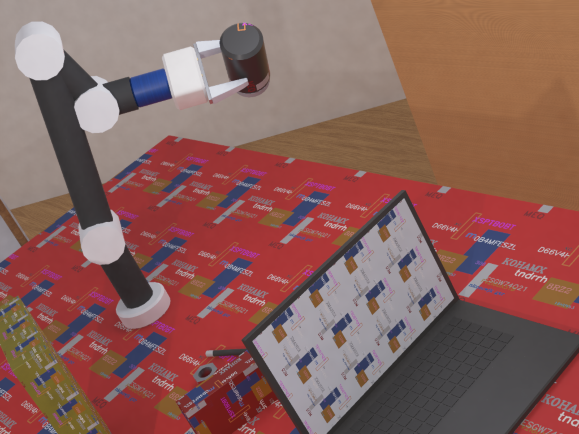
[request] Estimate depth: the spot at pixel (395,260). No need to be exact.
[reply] Approx. 1.4 meters
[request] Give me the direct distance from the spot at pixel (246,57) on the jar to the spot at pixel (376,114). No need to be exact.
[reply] Approx. 2.7 meters
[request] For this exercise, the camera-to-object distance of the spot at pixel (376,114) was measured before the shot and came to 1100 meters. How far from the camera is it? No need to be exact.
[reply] It looks closer to 4.3 meters, so I'd double-check that 1100 meters.
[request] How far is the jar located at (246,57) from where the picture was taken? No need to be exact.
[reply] Approx. 1.6 meters
